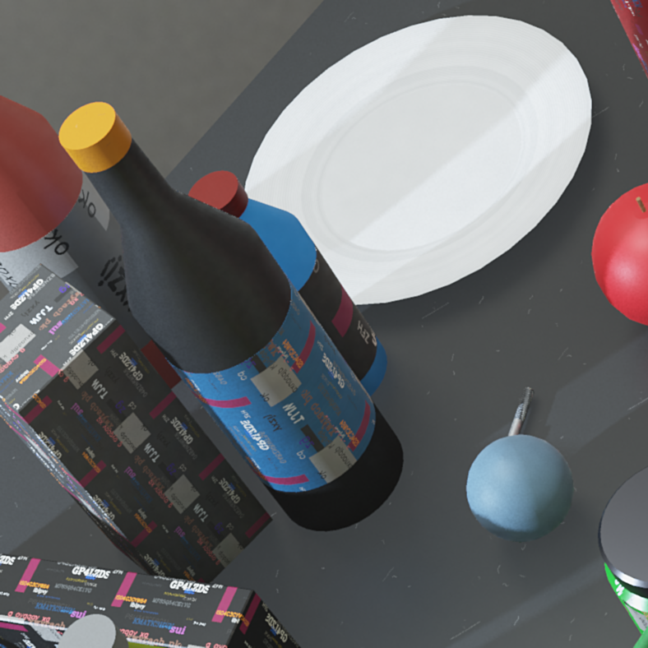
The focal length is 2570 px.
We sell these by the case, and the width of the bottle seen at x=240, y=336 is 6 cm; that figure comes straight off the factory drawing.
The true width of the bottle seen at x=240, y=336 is 6 cm.
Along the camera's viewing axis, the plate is 128 cm out.
